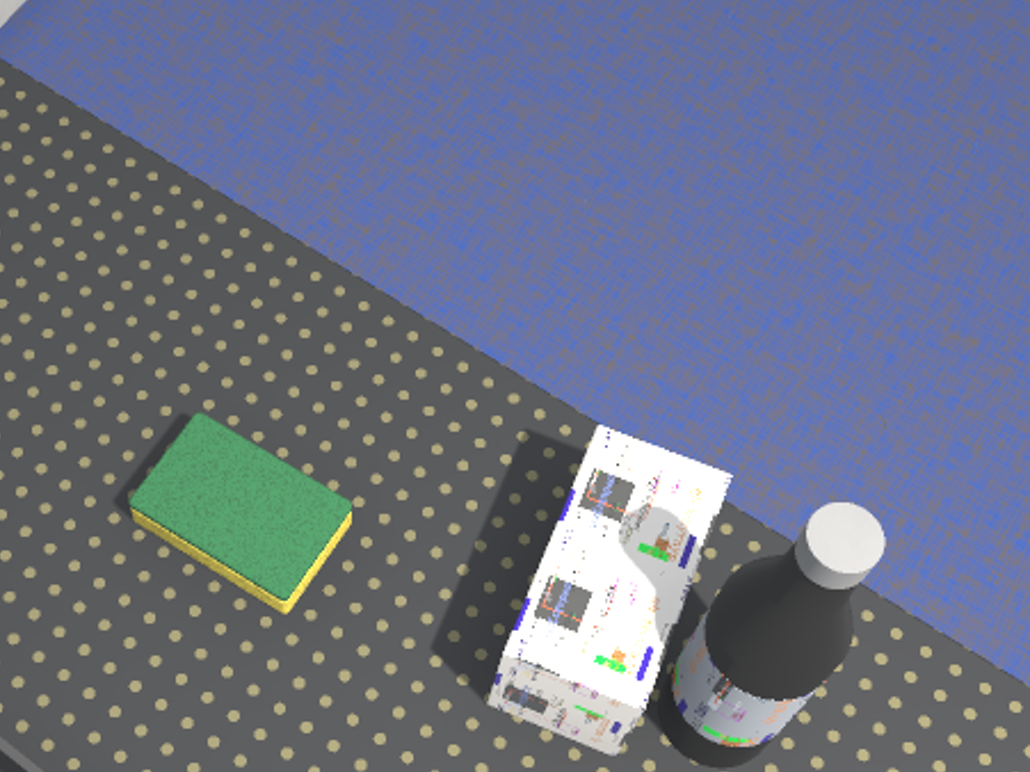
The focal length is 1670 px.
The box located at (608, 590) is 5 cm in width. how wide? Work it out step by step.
True size: about 5.0 cm, as given
No estimate is needed, so the answer is 5.0 cm.
